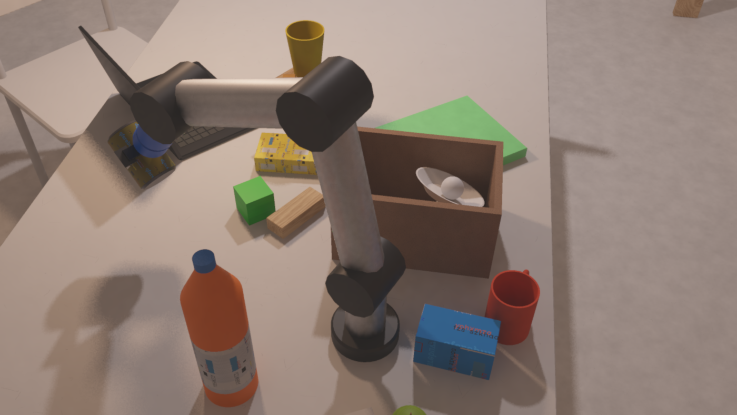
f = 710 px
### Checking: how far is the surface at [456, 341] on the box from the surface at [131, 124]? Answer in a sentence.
A string stretched from the surface at [456, 341] on the box to the surface at [131, 124] would measure 26.7 inches.

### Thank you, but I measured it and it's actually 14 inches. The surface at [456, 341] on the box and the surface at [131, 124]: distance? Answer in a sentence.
A straight line from the surface at [456, 341] on the box to the surface at [131, 124] would be 14 inches long.

